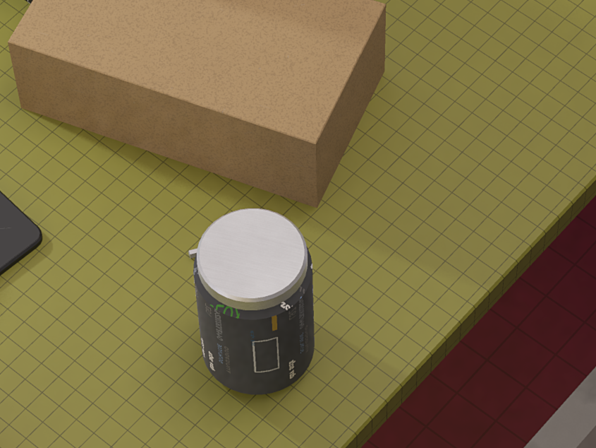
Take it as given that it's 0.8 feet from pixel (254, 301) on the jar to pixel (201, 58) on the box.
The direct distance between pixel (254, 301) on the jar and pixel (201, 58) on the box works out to 0.8 feet.
